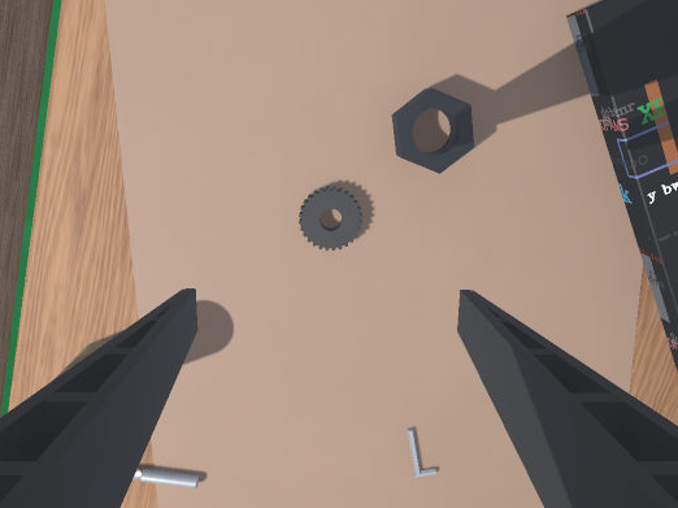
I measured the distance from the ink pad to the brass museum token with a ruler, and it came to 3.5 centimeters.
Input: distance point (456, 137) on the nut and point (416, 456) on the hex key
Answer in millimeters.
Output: 200
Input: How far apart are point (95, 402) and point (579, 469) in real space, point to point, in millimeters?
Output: 85
